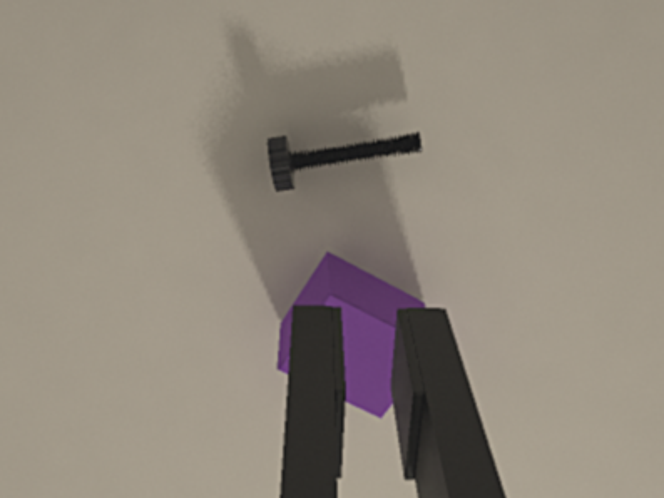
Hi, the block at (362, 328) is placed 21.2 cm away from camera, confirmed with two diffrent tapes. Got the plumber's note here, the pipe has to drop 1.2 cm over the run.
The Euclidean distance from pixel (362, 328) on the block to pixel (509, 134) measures 7.5 cm.
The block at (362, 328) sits 21.2 cm from the camera.
